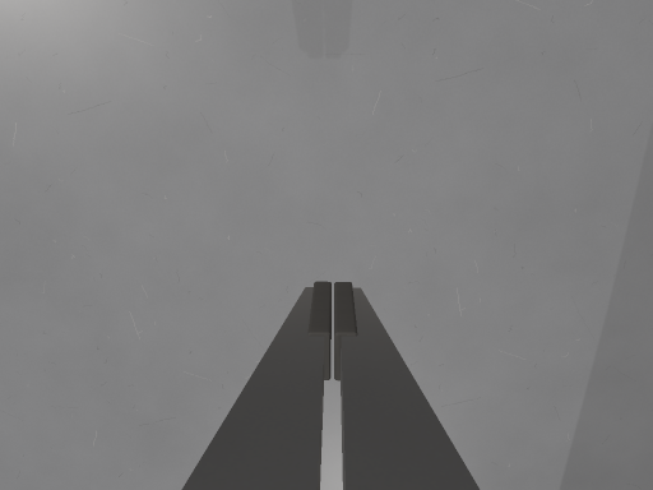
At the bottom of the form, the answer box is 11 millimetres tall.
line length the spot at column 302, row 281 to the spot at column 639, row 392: 180 millimetres.
